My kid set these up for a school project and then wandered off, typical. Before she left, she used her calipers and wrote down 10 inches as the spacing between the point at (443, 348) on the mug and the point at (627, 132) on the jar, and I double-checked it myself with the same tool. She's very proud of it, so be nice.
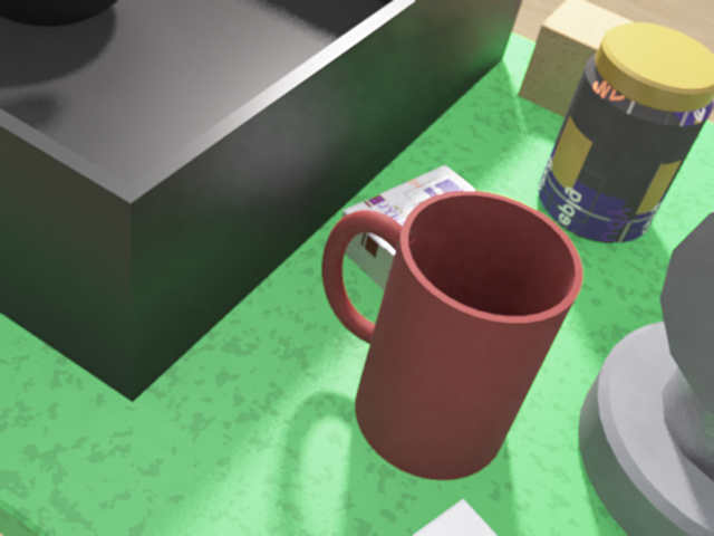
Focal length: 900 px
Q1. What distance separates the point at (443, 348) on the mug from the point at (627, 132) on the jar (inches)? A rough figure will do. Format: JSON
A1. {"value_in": 10}

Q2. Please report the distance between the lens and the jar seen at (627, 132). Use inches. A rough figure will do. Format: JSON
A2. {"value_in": 24}

